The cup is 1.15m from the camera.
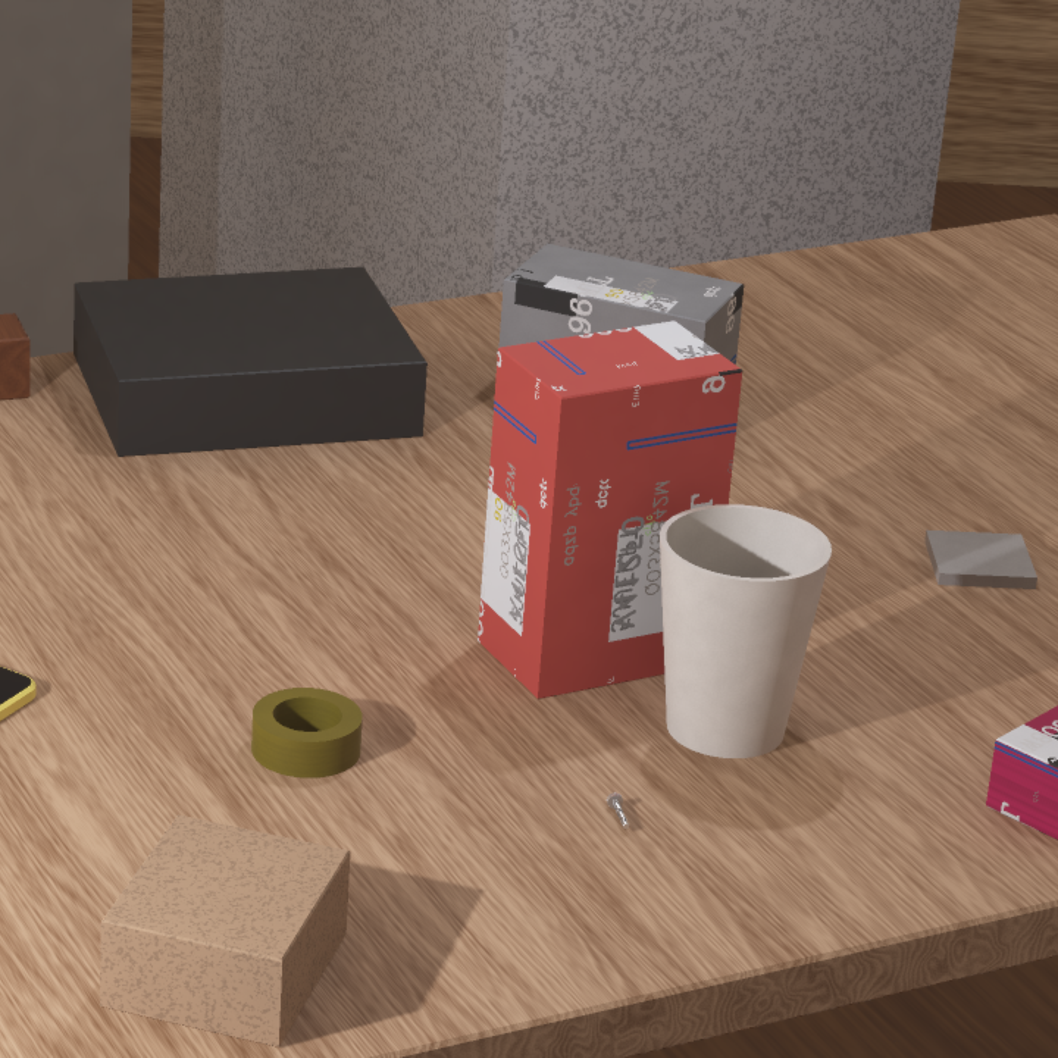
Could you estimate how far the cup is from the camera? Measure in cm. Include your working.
Depth = 115.0 cm (your figure)
Answer: 115.0 cm
